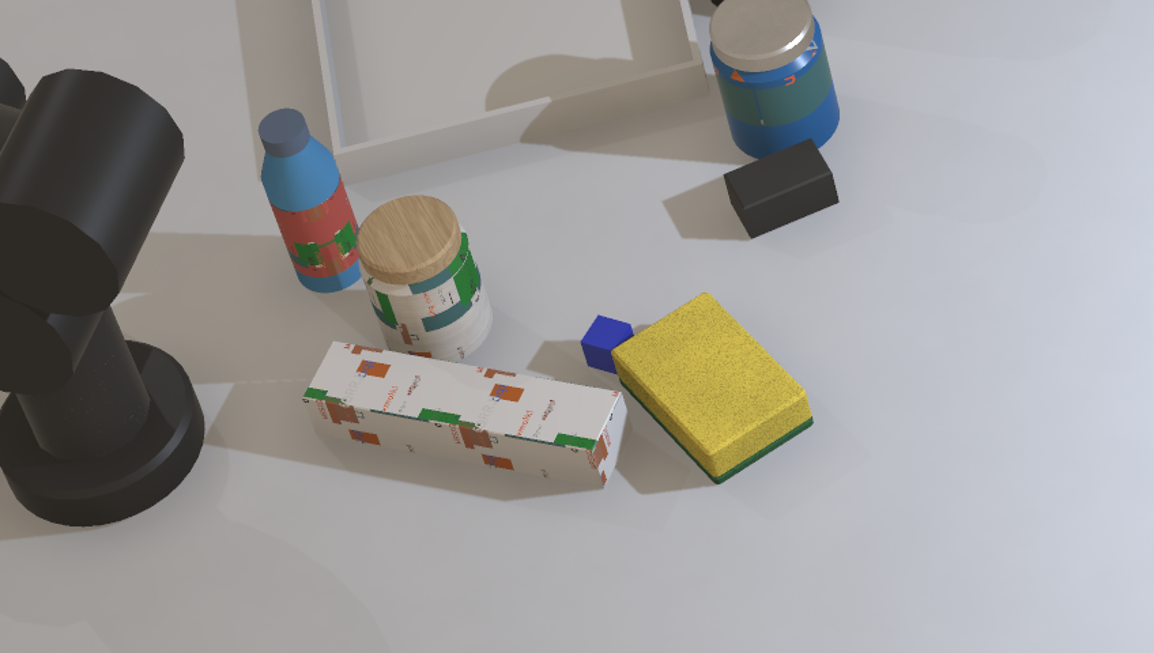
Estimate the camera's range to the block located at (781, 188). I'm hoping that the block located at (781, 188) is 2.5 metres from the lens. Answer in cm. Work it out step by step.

True size ≈ 4.4 cm
Edges: (768, 155), (794, 219)
Size in pixels = sqrt((794 - 768)^2 + (219 - 155)^2) = 69 px
Focal length ≈ 4610 px
Distance = focal length * true size / size in pixels = 4610 * 4.4 / 69 = 294.0 cm
